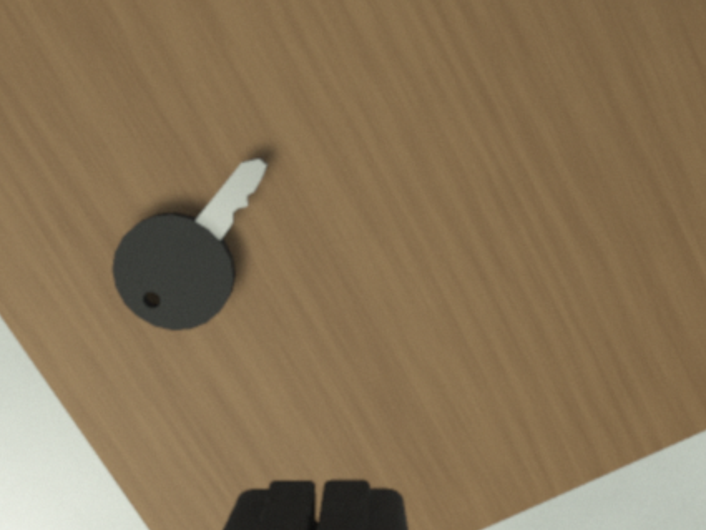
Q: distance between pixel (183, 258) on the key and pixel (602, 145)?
~9.4cm.
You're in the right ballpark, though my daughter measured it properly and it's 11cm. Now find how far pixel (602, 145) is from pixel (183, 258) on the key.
11cm.
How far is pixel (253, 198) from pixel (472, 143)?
~5.8cm.
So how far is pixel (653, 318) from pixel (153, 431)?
~14cm.
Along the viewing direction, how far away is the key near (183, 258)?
~21.4cm.
